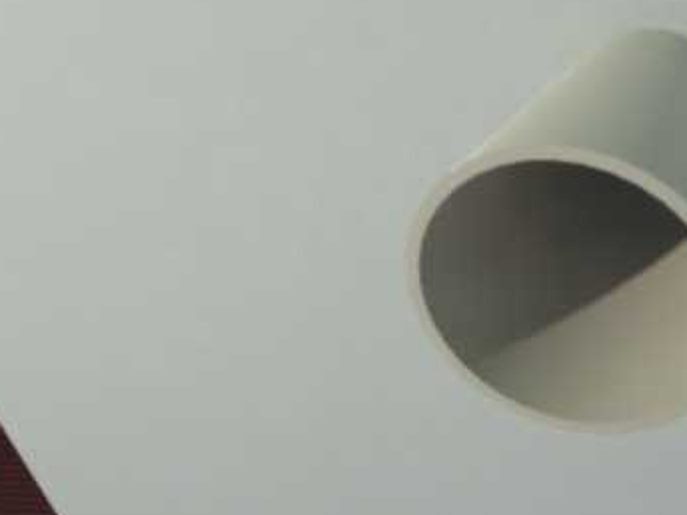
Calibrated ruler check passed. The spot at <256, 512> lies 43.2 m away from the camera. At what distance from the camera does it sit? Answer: 43.2 m can't be right. It looks like about 43.2 centimeters.
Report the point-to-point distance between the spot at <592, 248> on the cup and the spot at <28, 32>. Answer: Around 22.2 centimeters.
